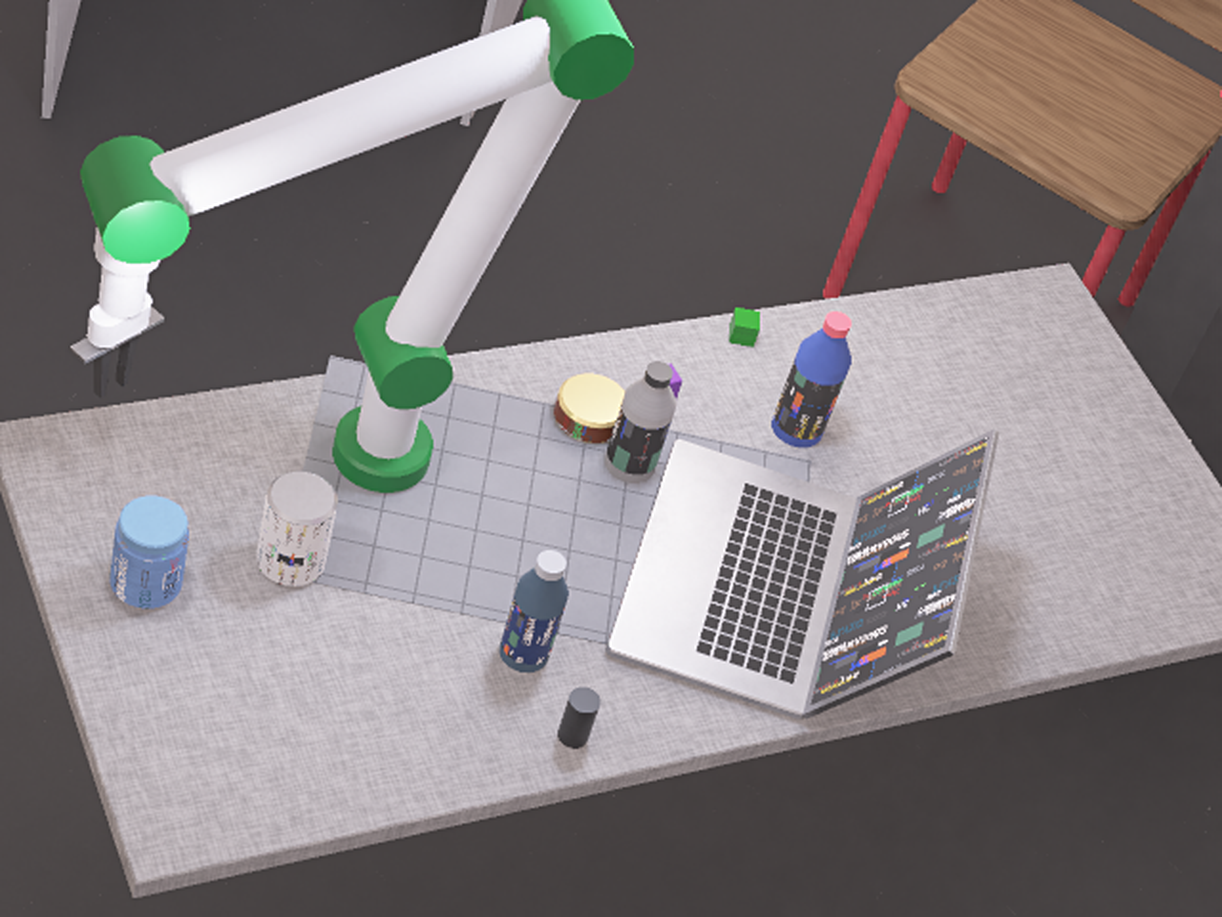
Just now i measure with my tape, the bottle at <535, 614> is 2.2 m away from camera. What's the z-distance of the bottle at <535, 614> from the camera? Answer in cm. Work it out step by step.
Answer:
Distance = 220.0 cm (your figure)
No estimate is needed, so the answer is 220.0 cm.
